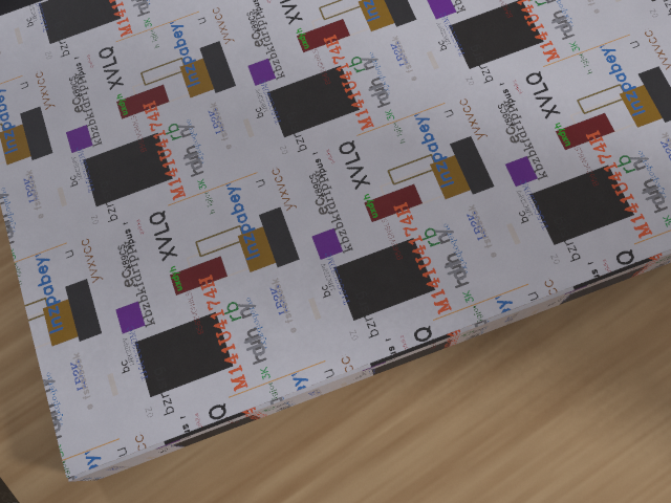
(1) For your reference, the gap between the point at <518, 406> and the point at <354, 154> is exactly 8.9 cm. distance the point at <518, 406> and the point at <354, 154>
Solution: Using the given value, 8.9 cm.
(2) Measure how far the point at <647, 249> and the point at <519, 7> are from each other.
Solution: Straight line: 8.5 cm.
